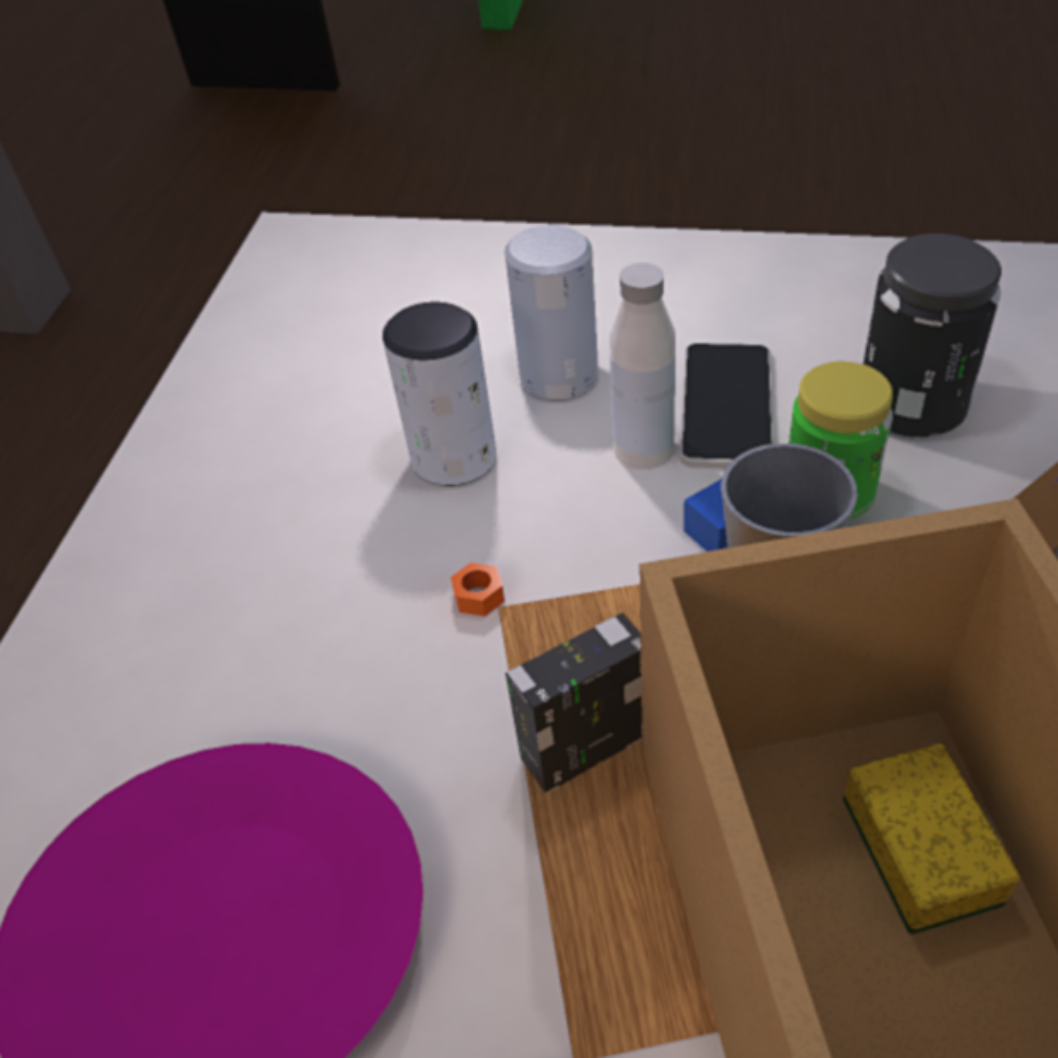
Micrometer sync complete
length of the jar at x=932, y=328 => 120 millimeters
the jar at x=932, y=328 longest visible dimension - 120 millimeters.
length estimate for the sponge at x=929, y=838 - 76 millimeters.
